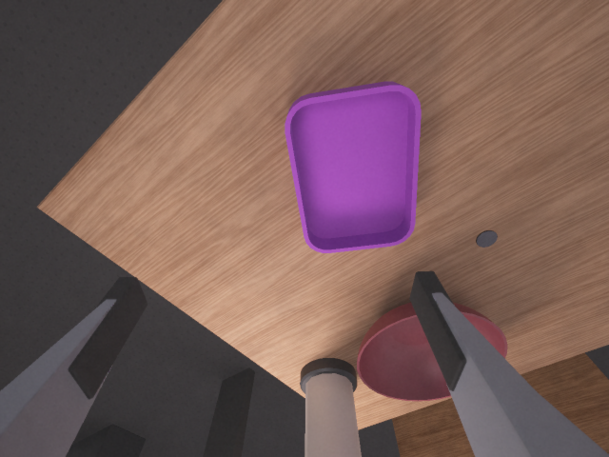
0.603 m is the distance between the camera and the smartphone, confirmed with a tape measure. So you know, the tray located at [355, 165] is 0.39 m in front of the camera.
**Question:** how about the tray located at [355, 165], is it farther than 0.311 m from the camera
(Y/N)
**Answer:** Y.

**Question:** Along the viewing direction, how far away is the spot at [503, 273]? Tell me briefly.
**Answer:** That's 0.49 m.

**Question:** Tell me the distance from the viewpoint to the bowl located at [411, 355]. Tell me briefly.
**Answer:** The depth is 0.588 m.

